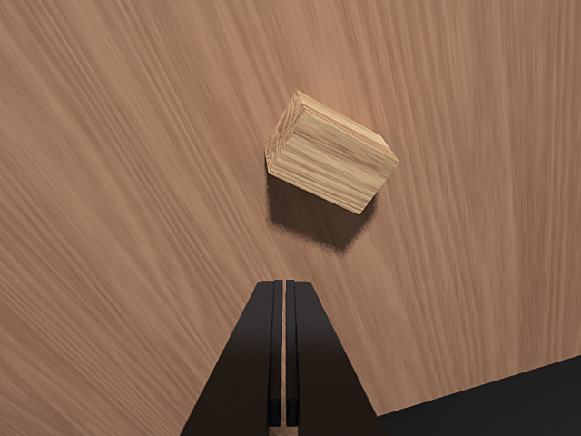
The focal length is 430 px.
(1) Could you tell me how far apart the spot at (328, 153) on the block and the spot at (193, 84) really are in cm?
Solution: About 7.3 cm, straight-line.
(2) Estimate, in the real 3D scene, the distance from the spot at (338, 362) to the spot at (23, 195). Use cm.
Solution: Around 22.2 cm, point to point.
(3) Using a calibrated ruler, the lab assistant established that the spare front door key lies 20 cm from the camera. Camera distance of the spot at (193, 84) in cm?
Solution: Roughly 20.8 cm from the viewpoint.
